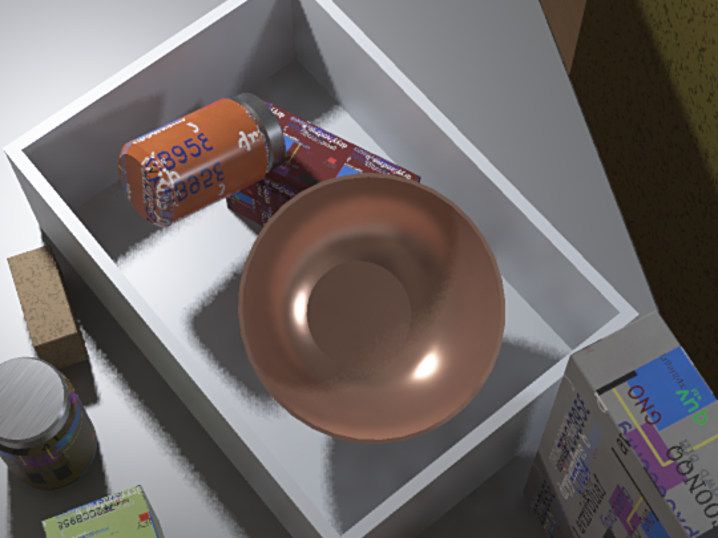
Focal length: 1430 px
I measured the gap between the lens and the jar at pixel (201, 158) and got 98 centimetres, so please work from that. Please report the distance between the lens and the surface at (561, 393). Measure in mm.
approx. 831 millimeters
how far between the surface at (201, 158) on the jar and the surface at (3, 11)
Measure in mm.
approx. 331 millimeters
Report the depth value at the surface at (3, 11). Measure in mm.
approx. 1210 millimeters
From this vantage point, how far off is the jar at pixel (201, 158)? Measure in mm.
980 millimeters
